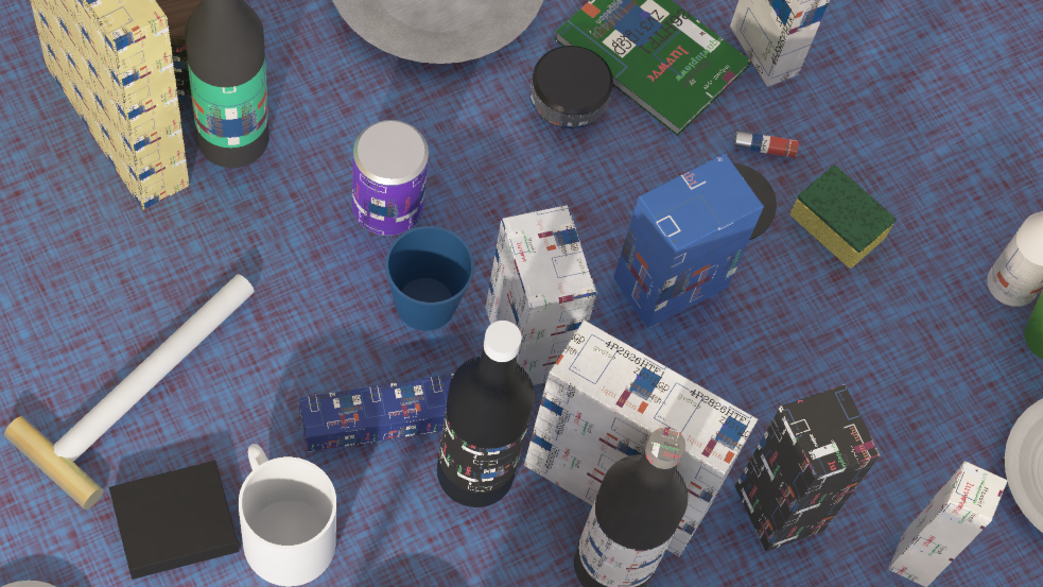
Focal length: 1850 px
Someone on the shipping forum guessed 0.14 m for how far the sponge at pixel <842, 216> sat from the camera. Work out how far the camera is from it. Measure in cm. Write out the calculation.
True span ≈ 9.2 cm
Opposite edges: (808, 186), (875, 246)
Apparent span = √((875 − 808)² + (246 − 186)²) = 90 px
Distance from the camera = focal length × true span / apparent span = 1850 × 9.2 / 90 = 189.1 cm
